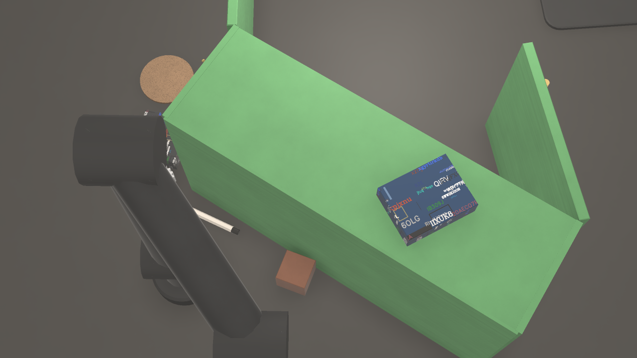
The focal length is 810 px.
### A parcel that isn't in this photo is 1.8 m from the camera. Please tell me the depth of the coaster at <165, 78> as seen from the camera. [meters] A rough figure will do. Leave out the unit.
1.36

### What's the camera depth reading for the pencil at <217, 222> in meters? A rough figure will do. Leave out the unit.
1.27

